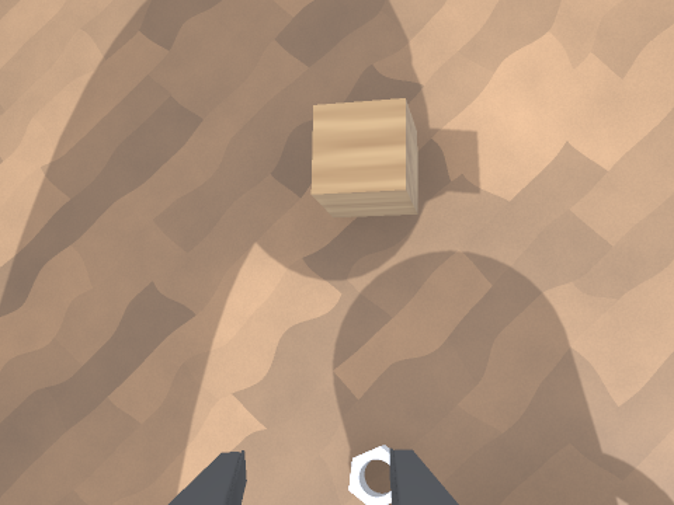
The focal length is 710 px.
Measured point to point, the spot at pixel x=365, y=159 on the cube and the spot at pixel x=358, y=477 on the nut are 11.4 centimetres apart.
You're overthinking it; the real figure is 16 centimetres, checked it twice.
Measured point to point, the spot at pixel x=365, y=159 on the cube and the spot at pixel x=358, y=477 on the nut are 16 centimetres apart.
